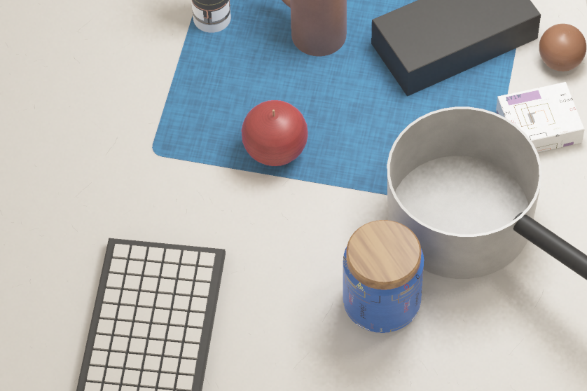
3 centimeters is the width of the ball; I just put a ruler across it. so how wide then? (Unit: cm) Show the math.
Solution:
Actual size = 3.0 cm (given)
Answer: 3.0 cm
